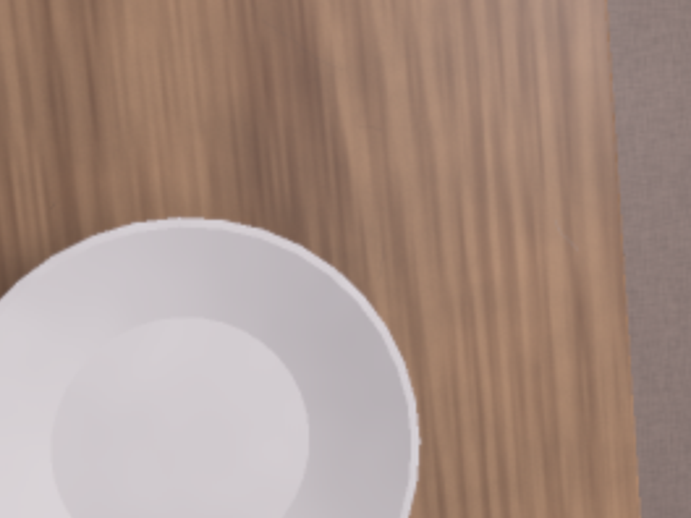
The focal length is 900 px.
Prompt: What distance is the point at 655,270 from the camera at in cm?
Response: 135.4

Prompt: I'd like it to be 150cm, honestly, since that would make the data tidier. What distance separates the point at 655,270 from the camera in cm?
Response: 135.4

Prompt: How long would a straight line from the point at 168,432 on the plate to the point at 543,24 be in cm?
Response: 20.6

